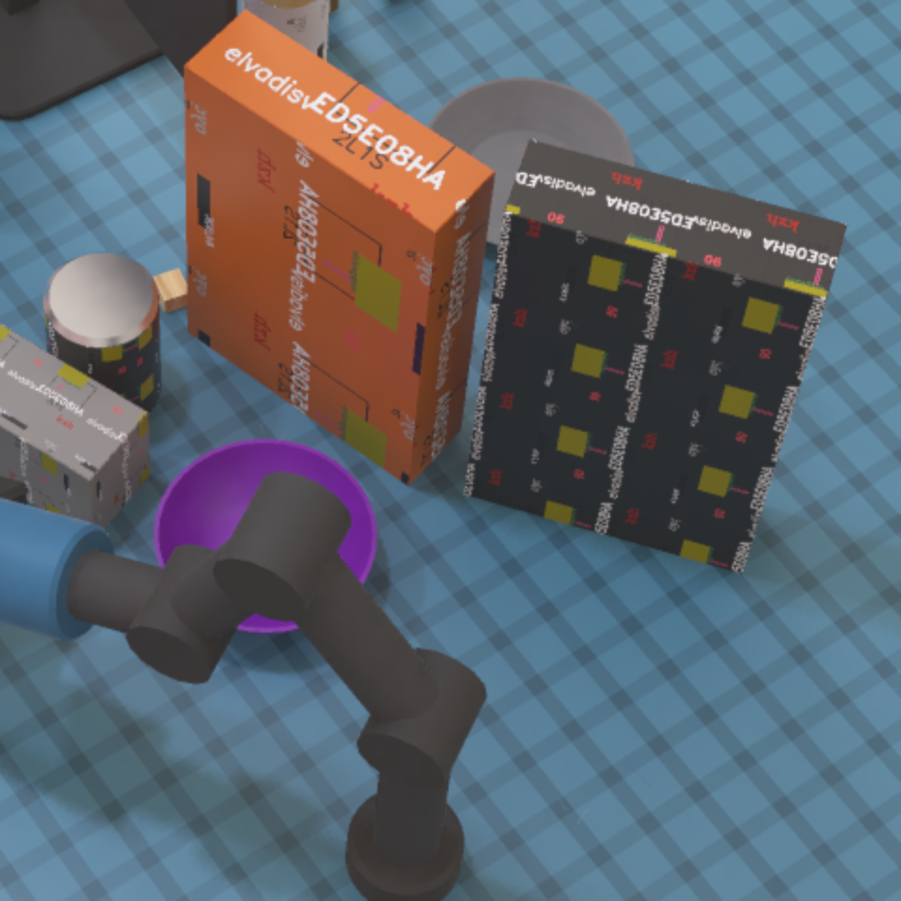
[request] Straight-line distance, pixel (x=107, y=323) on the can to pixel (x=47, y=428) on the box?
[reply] roughly 0.08 meters
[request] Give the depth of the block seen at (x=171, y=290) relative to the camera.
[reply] About 2.03 meters.
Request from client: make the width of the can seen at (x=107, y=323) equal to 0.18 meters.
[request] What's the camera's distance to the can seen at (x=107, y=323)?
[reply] I'd say 1.9 meters.
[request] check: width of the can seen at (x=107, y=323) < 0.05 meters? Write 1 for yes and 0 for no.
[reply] 0
